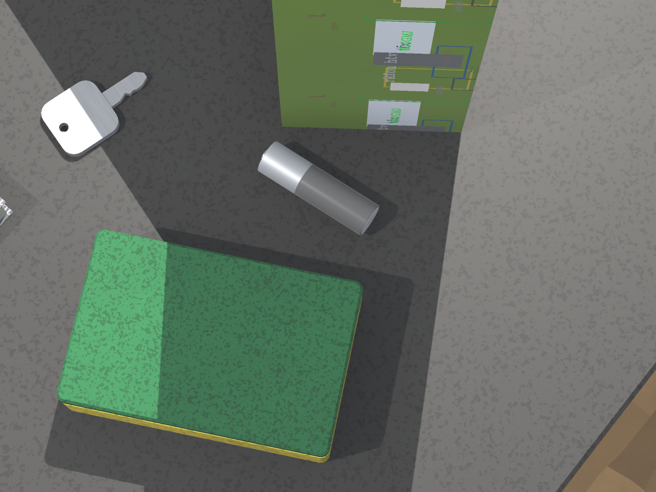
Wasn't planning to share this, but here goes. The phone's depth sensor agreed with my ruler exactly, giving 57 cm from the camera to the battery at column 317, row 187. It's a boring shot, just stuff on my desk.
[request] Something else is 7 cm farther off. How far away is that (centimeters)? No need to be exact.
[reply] 64 cm.
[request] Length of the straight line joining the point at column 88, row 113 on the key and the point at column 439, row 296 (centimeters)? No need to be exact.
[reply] 15 cm.
